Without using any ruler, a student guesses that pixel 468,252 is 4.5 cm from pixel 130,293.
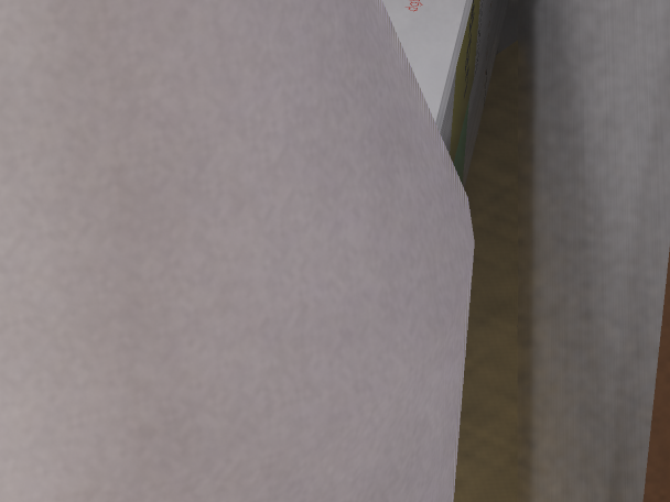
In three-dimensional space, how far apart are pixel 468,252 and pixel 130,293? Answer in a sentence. I get 4 cm.
